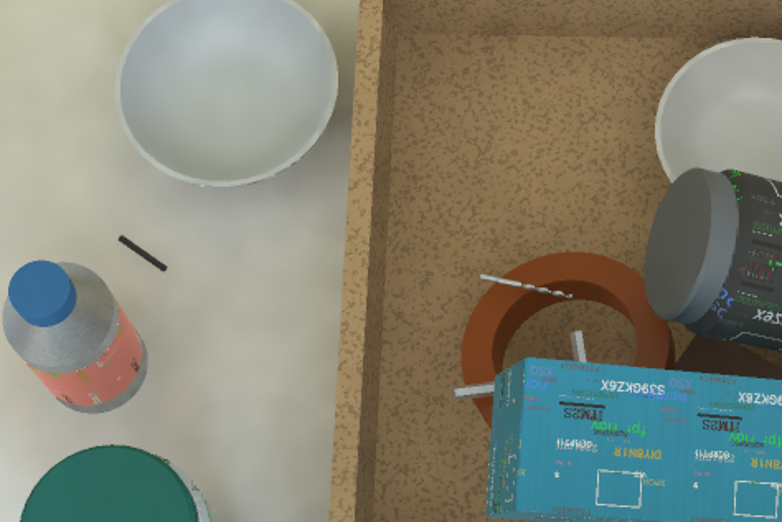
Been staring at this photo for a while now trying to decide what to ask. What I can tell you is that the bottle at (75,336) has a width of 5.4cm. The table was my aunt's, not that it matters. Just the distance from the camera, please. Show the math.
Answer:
Real span ~ 5.4 cm (from the question)
Opposite edges: (32, 370), (114, 299)
Span in the image = sqrt((114 - 32)**2 + (370 - 299)**2) = 108 px
Focal length ~ 1990 px
Distance = focal length * real span / span in the image = 1990 * 5.4 / 108 = 99.5 cm
